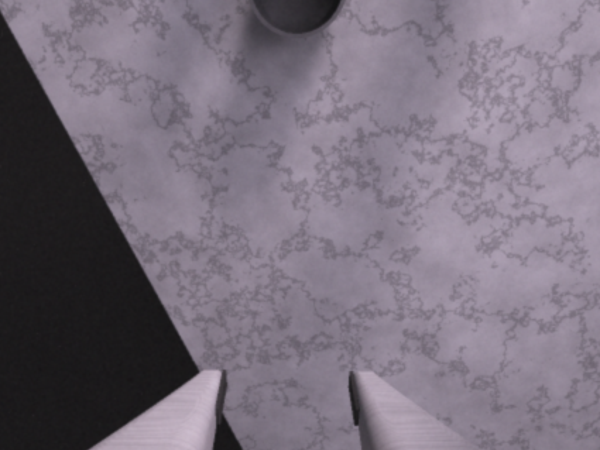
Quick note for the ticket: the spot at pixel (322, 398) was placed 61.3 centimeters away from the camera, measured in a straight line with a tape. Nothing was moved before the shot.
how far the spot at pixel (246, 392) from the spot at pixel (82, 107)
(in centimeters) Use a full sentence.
The direct distance between the spot at pixel (246, 392) and the spot at pixel (82, 107) works out to 38.1cm.

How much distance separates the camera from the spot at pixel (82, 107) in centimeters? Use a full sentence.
Measured from the camera, the spot at pixel (82, 107) is 46.8cm away.

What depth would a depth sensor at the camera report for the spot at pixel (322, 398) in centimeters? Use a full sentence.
Along the camera's viewing axis, the spot at pixel (322, 398) is 61.3cm out.

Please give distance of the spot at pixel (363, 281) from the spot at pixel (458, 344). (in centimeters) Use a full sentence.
Between the spot at pixel (363, 281) and the spot at pixel (458, 344), the distance is 14.5cm.

